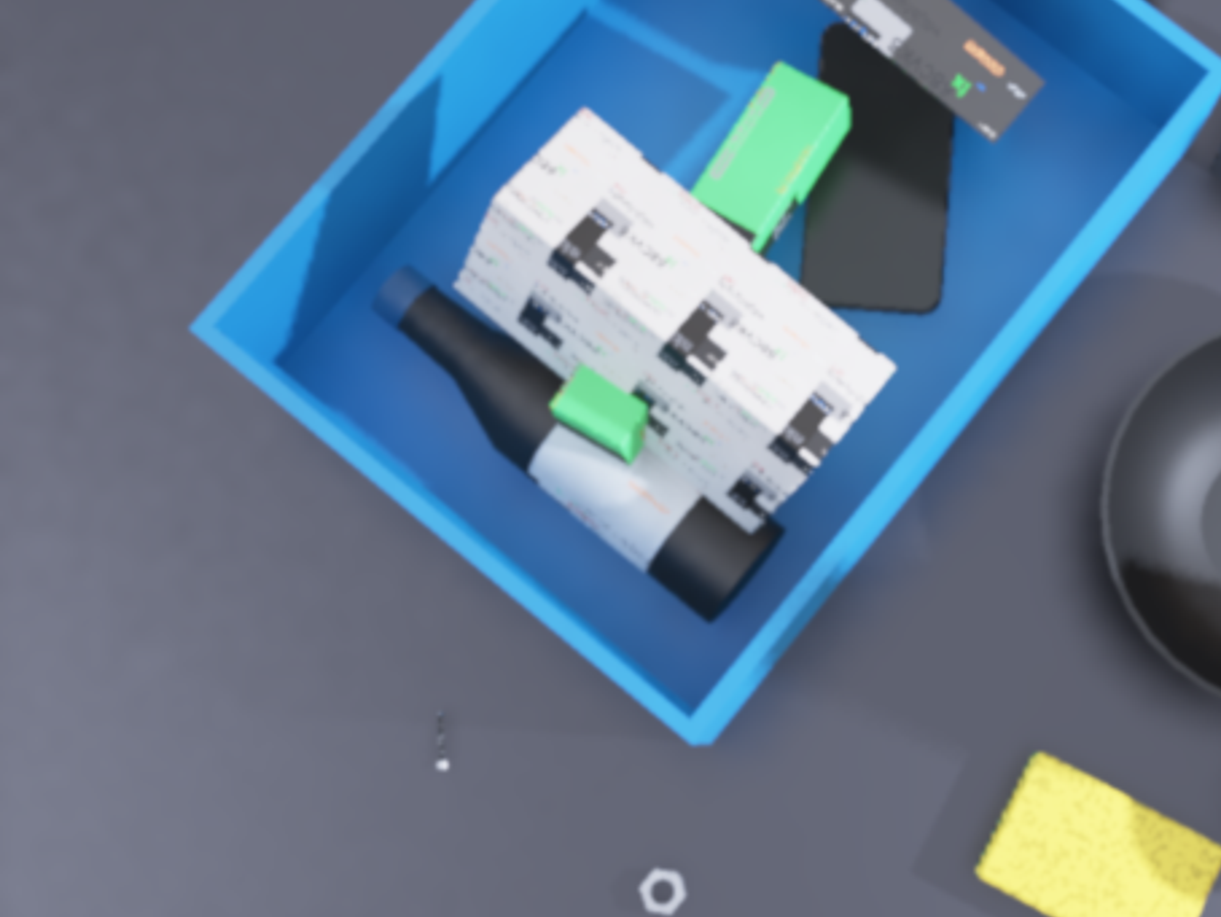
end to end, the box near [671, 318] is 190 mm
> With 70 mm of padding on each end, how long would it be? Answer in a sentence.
That comes to 330 mm.
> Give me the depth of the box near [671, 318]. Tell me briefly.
Depth: 982 mm.
